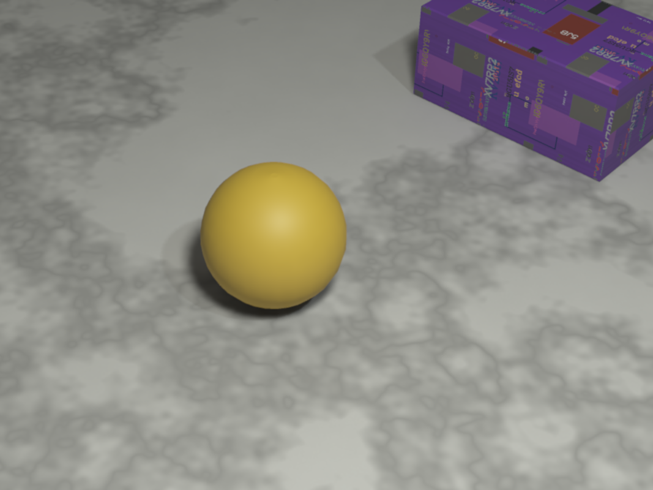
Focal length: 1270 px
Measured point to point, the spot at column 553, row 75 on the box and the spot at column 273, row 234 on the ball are 20.1 centimeters apart.
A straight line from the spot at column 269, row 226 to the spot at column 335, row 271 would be 4.3 centimeters long.
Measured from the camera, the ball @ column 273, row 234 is 54.6 centimeters away.
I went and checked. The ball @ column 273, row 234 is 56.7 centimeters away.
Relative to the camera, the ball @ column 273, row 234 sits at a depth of 56.7 centimeters.
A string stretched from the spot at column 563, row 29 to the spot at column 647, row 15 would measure 16.7 centimeters.
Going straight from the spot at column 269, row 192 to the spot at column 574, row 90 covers 20.2 centimeters.
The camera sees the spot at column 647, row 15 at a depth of 85.3 centimeters.
